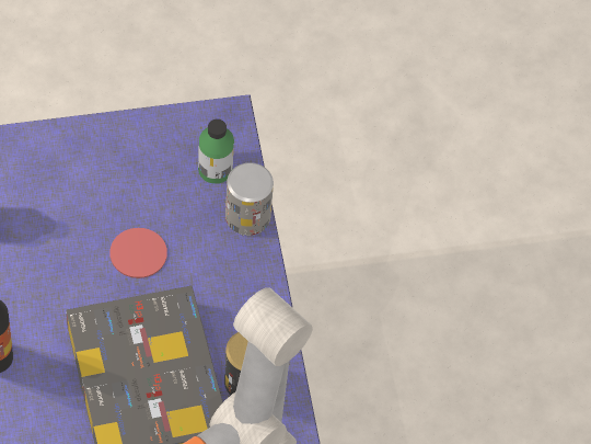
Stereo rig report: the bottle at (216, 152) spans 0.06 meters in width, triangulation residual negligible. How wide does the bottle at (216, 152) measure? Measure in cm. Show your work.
Real span = 6.0 cm (your figure)
There's nothing to calculate: the width is 6.0 cm.
